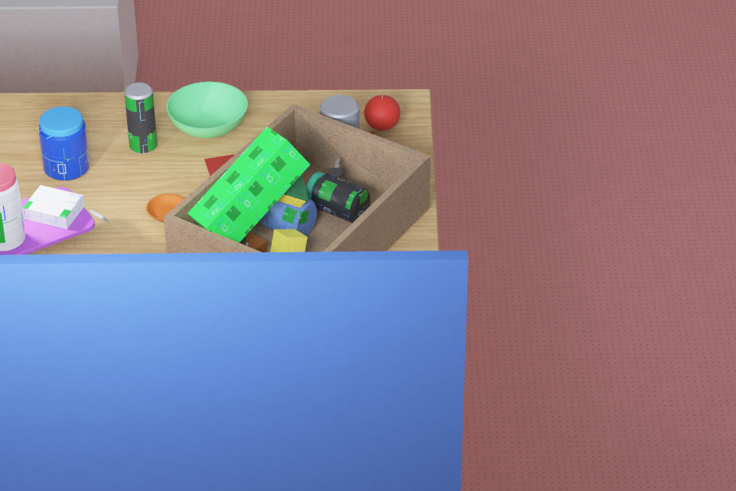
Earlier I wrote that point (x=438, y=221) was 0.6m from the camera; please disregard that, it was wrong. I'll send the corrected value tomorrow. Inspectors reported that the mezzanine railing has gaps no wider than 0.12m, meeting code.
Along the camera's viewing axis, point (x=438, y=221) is 5.14m out.
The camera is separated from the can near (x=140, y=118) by 4.09m.
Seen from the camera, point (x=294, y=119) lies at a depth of 4.07m.
